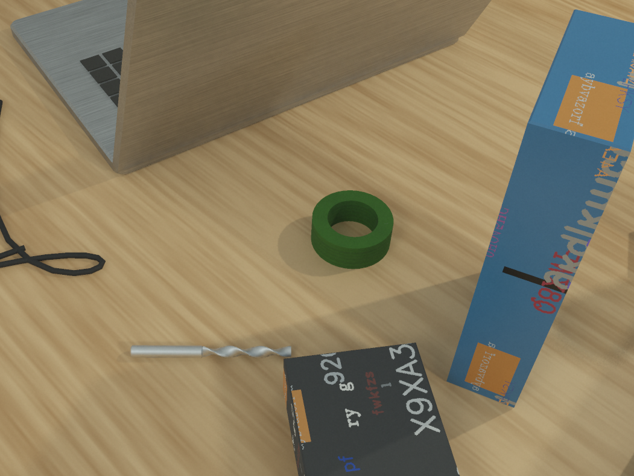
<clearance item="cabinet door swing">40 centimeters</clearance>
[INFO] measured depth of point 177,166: 53.2 centimeters
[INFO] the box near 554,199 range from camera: 30.8 centimeters
